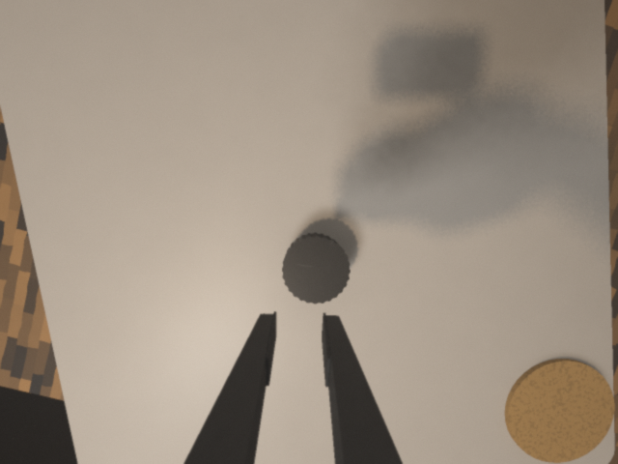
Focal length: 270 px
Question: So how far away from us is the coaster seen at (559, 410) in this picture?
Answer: About 221mm.

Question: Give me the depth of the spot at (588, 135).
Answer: About 206mm.

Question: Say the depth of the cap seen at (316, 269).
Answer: About 183mm.

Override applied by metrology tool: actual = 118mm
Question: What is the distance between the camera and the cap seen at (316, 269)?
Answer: 118mm.

